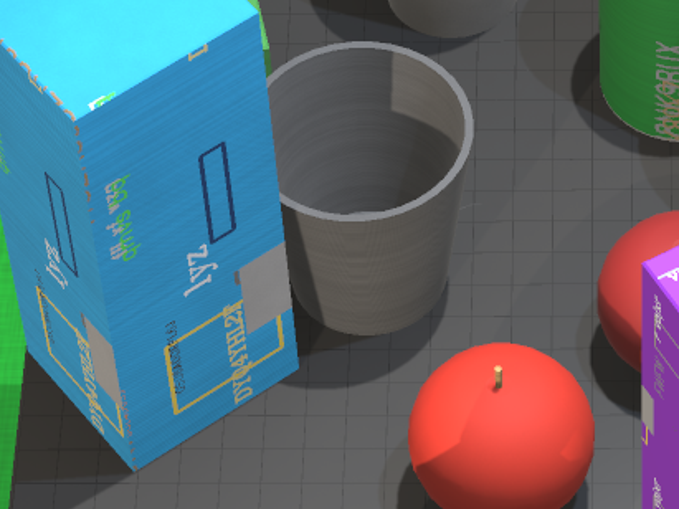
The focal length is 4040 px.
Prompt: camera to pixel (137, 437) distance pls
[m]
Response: 1.47 meters.

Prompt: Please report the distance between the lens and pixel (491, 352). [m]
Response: 1.43 meters.

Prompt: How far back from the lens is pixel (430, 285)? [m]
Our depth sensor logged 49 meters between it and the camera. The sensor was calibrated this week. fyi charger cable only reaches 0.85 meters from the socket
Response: About 1.5 meters, going by the photo. Is 49 meters a typo?

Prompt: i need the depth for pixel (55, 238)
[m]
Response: 1.41 meters.

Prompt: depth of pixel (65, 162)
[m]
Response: 1.35 meters.

